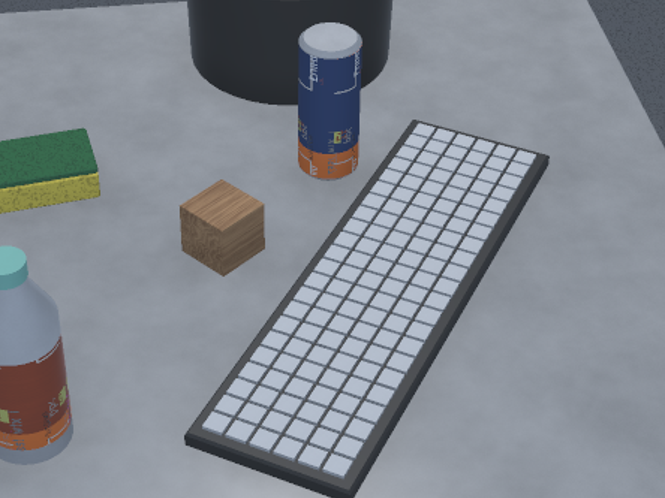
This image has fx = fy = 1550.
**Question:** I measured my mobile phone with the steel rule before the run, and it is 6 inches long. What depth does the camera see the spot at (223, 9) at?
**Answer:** Roughly 55.2 inches

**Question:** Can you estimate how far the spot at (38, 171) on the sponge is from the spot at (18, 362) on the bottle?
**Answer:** Roughly 12.3 inches

